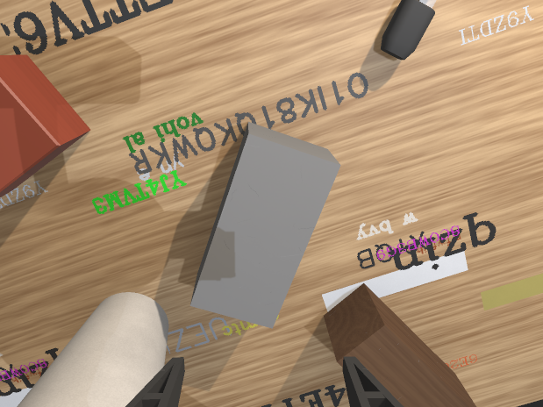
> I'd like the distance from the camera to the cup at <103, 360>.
0.205 m
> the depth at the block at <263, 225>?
0.224 m
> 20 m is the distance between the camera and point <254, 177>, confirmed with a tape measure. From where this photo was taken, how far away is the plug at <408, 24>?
0.216 m
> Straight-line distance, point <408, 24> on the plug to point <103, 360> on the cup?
0.221 m
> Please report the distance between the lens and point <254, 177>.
20 m can't be right. It looks like about 0.215 m.
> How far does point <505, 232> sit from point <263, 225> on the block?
0.16 m
